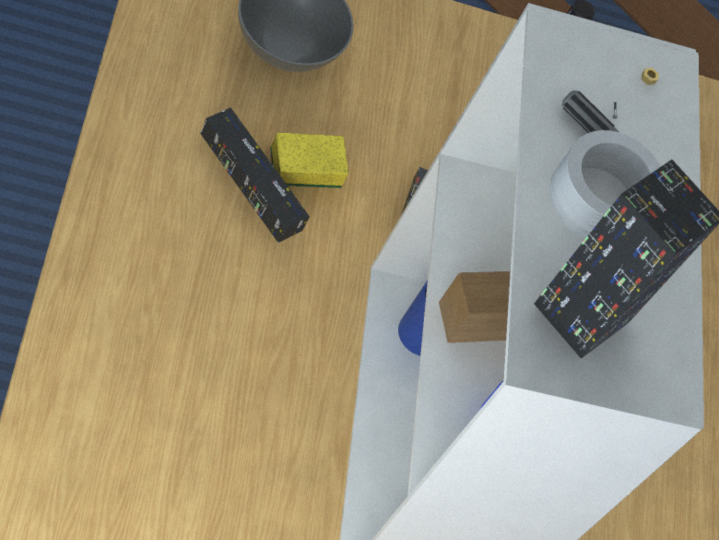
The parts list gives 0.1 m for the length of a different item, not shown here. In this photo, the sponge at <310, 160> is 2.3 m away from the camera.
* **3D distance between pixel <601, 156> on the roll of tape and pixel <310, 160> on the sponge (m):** 0.7
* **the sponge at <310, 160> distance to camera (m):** 2.3
